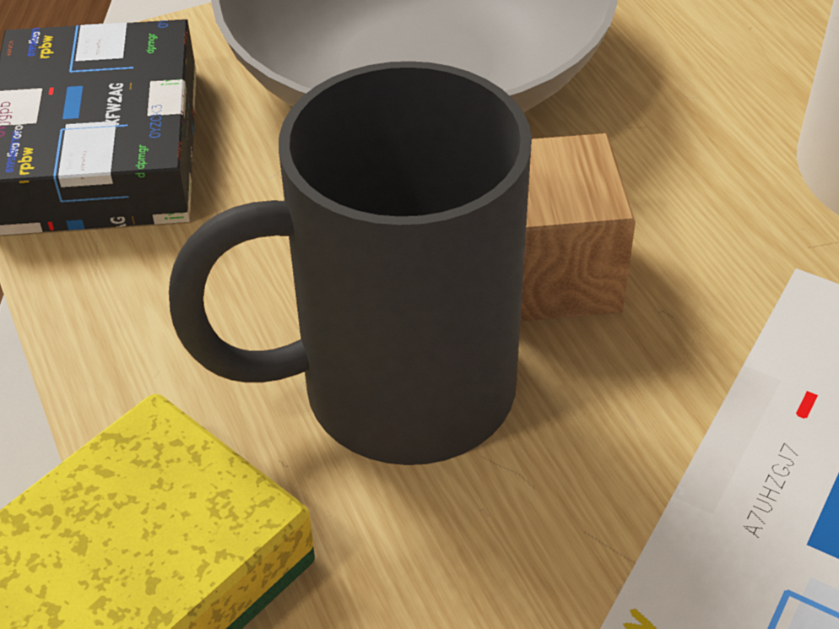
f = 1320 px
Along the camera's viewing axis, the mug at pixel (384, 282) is 35 centimetres out.
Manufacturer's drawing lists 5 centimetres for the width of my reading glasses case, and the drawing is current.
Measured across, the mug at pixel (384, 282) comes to 9 centimetres.
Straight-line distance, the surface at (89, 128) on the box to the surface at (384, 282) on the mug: 18 centimetres.
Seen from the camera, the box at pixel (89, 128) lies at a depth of 48 centimetres.
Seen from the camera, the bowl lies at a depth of 57 centimetres.
